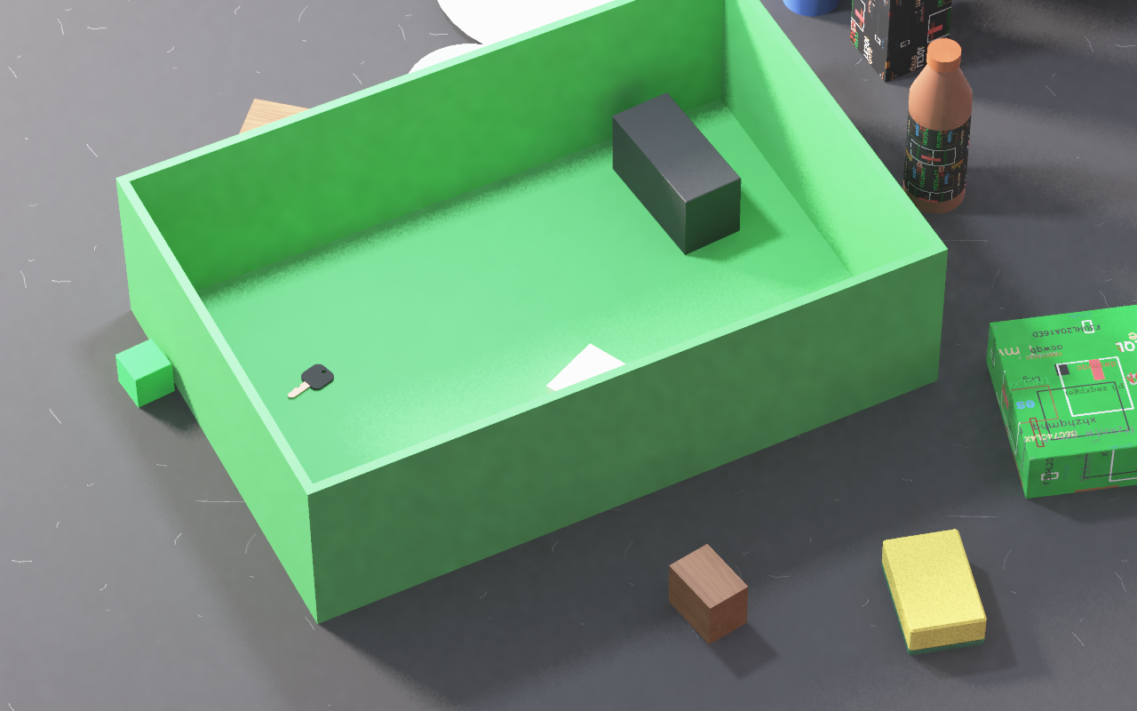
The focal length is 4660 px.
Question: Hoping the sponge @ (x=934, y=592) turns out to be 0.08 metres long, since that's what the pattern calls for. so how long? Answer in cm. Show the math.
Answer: Depth ~ 391.7 cm
Opposite edges: (916, 535), (951, 648)
Span in pixels = sqrt((951 - 916)**2 + (648 - 535)**2) = 118 px
Actual span = depth * span in pixels / focal length = 391.7 * 118 / 4660 = 9.9 cm
